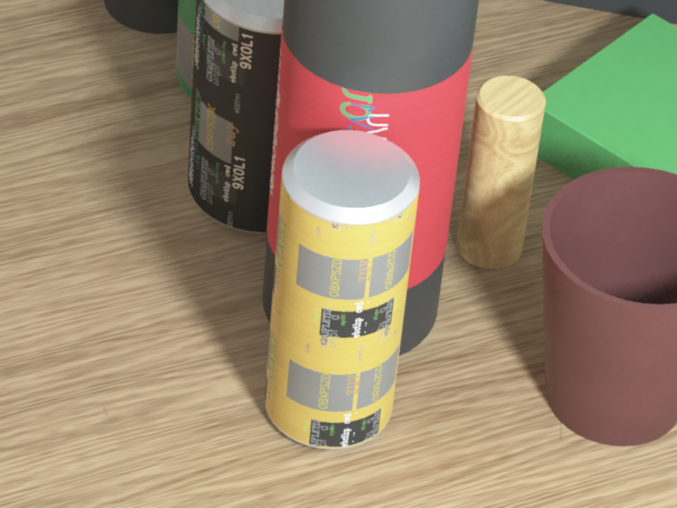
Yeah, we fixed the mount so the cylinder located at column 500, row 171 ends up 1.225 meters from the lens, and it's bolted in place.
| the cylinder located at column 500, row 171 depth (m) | 1.225 |
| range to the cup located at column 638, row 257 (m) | 1.205 |
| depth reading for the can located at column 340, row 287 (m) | 1.113 |
